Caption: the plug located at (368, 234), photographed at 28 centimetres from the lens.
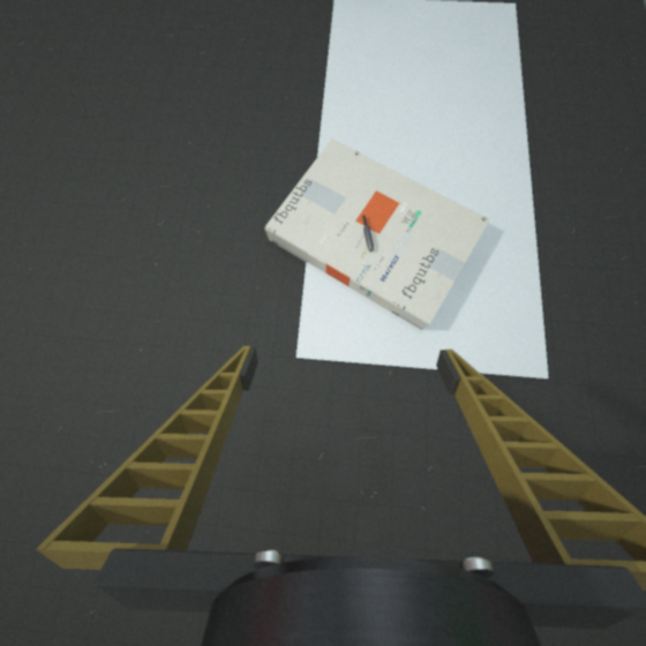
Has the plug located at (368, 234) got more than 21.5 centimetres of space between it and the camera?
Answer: yep
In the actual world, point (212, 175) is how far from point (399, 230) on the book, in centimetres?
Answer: 23.3 centimetres
